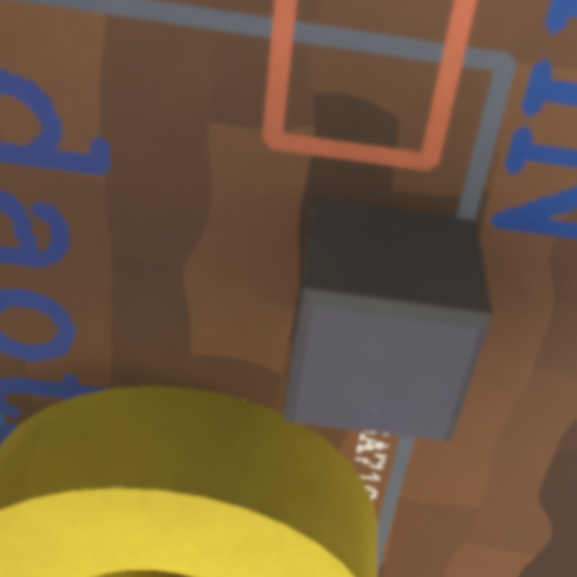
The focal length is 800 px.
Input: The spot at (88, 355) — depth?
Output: Around 12.6 cm.
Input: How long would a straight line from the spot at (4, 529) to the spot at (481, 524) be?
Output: Around 7.8 cm.
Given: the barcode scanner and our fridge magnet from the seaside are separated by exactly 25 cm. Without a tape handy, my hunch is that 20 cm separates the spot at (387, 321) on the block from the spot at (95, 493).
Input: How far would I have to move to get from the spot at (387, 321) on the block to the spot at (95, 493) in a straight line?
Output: Around 5.2 cm.
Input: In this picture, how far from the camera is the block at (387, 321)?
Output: Around 8.9 cm.
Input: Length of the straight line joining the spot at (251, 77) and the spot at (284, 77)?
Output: Around 0.4 cm.
